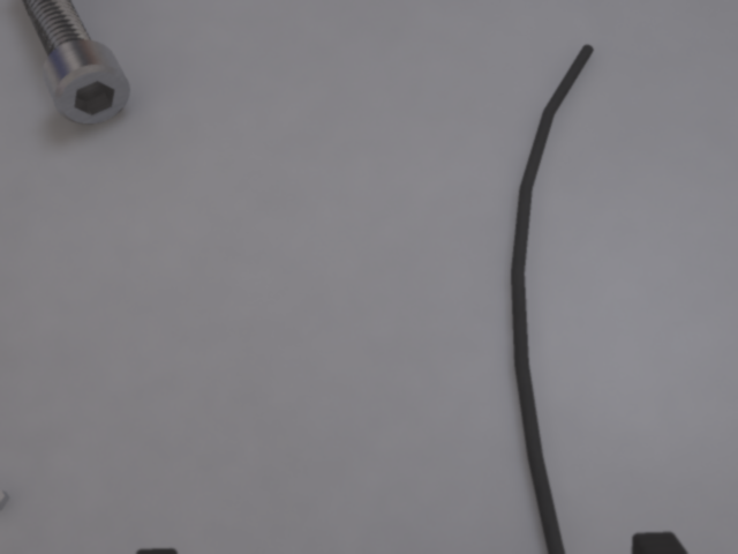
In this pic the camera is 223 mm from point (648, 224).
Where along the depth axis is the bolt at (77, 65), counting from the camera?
235 mm.
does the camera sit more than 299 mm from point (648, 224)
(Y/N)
N.
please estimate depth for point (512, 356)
206 mm.
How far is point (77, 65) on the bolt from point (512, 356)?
162 mm.
